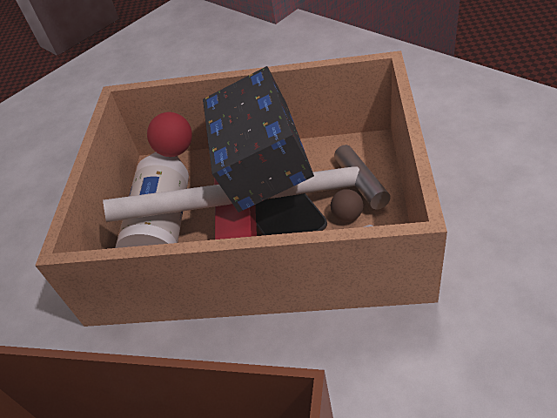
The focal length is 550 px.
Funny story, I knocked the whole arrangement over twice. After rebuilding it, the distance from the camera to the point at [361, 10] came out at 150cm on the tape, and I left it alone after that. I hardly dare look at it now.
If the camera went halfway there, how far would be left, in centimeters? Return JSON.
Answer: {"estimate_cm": 75}
